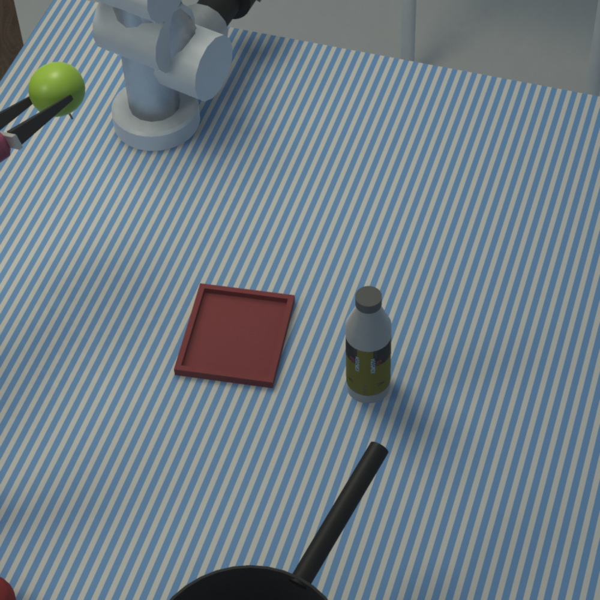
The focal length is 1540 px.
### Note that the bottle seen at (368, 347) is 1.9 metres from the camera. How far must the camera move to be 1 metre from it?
0.9 metres

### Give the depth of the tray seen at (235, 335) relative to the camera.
2.06 metres

